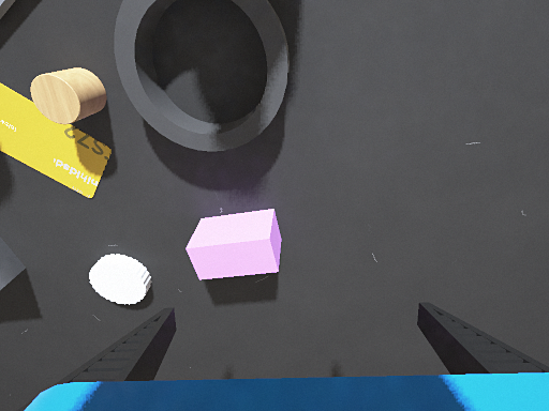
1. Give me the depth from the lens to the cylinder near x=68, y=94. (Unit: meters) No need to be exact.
About 0.18m.
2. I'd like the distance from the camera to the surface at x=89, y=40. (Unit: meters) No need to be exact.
About 0.19m.
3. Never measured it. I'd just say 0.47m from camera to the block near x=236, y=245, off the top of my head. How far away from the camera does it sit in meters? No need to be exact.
About 0.22m.
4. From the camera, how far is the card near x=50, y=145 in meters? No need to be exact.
About 0.23m.
